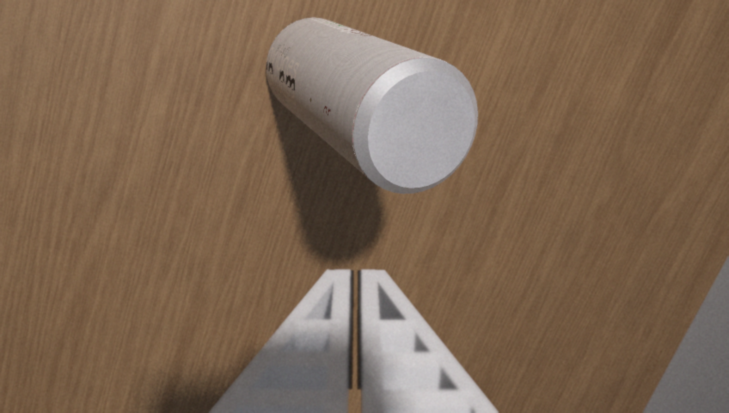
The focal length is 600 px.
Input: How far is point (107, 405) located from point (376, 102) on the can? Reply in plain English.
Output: It comes to 276 mm.
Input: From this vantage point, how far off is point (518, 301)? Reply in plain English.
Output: I'd estimate 478 mm.
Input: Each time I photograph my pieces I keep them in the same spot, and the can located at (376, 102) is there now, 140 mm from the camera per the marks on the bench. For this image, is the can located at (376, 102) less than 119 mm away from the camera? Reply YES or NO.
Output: NO
